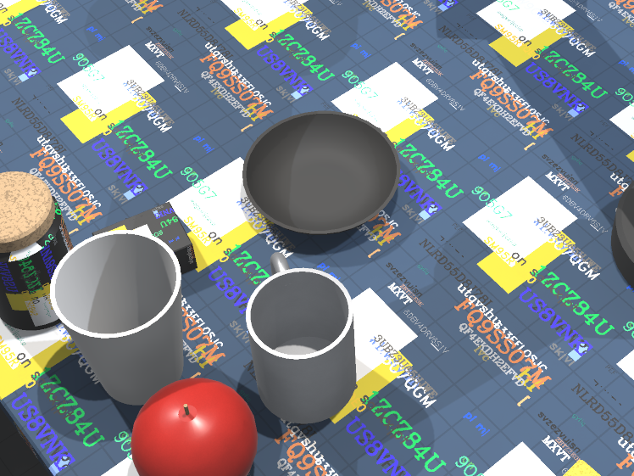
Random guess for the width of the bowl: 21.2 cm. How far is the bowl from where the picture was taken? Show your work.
True size: about 12.4 cm
Opposite edges: (242, 173), (399, 173)
Size in pixels = 399 - 242 = 157 px
Focal length: about 1270 px
Depth = focal length * true size / size in pixels = 1270 * 12.4 / 157 = 100.3 cm
